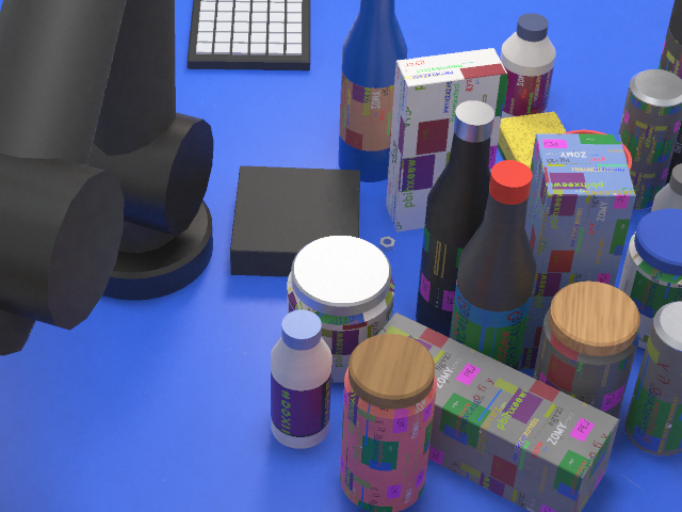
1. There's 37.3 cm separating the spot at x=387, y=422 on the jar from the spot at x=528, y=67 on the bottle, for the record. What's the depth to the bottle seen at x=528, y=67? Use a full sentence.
The depth of the bottle seen at x=528, y=67 is 101.2 cm.
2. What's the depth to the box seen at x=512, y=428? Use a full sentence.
Relative to the camera, the box seen at x=512, y=428 sits at a depth of 78.1 cm.
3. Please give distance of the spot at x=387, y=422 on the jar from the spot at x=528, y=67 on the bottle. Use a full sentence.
A string stretched from the spot at x=387, y=422 on the jar to the spot at x=528, y=67 on the bottle would measure 37.3 cm.
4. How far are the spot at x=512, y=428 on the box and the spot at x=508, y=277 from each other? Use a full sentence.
Measured in 3D, the distance from the spot at x=512, y=428 on the box to the spot at x=508, y=277 is 8.5 cm.
